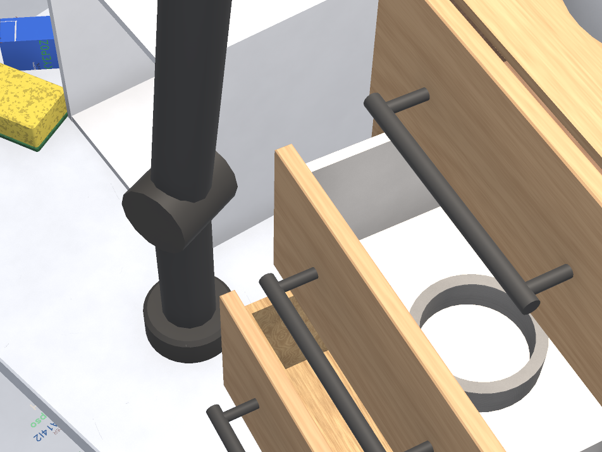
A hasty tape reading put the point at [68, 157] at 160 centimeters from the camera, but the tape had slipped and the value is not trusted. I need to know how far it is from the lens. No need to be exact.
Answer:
130 centimeters
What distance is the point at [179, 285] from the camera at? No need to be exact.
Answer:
109 centimeters
